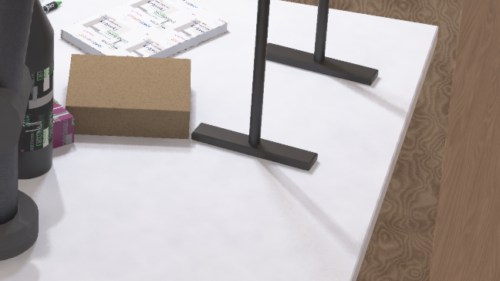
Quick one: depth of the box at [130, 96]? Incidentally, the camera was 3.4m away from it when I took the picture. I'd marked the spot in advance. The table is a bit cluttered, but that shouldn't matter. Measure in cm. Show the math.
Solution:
Depth = 340.0 cm (your figure)
There's nothing to calculate: the depth is 340.0 cm.
